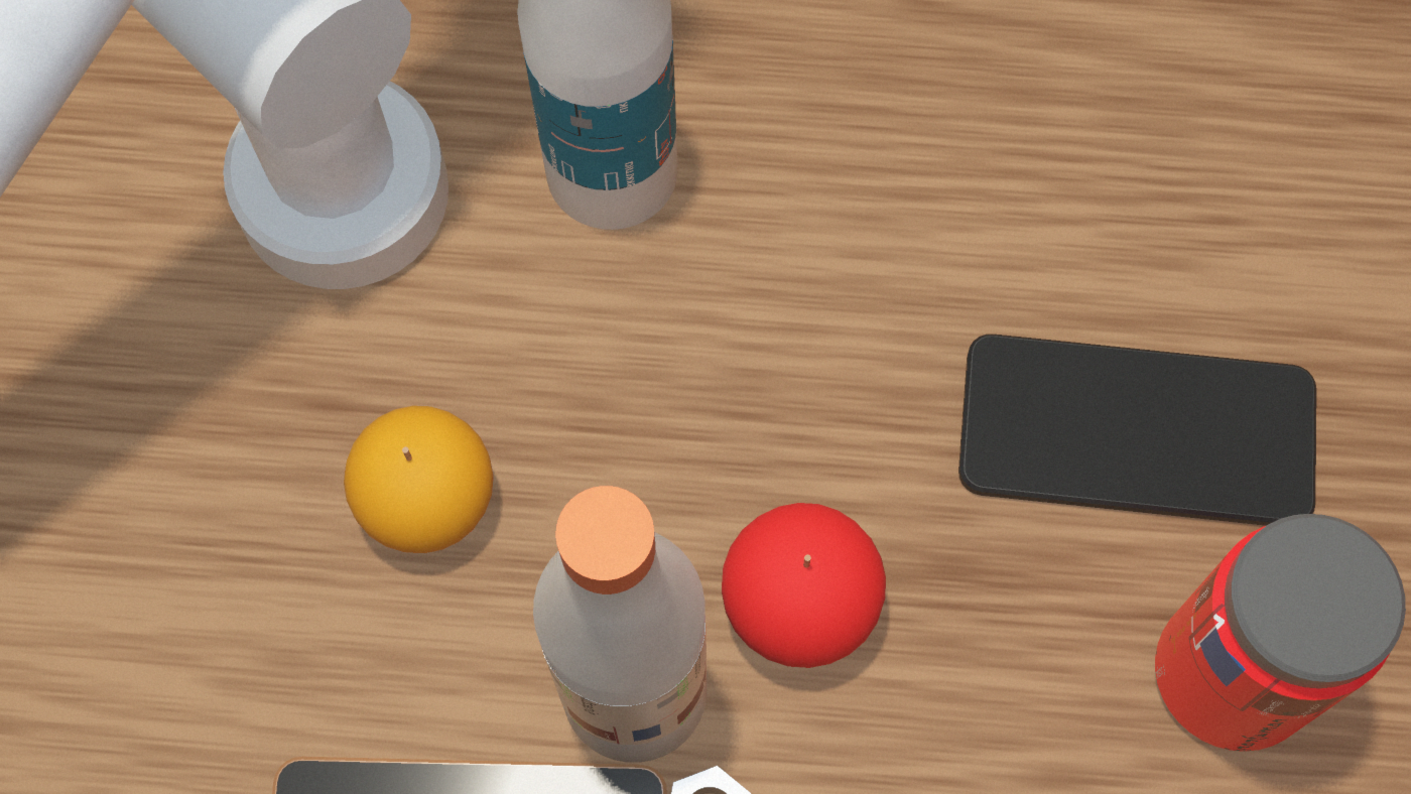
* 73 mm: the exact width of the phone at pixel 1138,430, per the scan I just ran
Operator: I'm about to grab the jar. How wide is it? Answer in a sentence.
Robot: The true width of the jar is 64 mm.
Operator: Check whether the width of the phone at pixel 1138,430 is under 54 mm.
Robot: no
